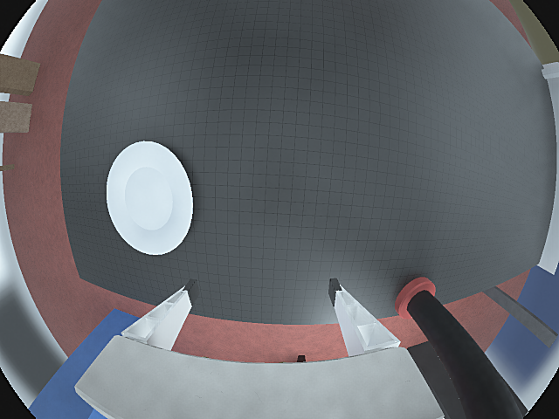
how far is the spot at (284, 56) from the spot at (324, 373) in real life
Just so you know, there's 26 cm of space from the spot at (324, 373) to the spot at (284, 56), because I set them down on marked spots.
I get 26 cm.
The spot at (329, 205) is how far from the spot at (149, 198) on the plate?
Straight line: 21.5 cm.
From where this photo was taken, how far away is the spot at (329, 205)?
The camera is 21.7 cm from the spot at (329, 205).
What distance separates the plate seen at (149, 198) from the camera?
21 cm.
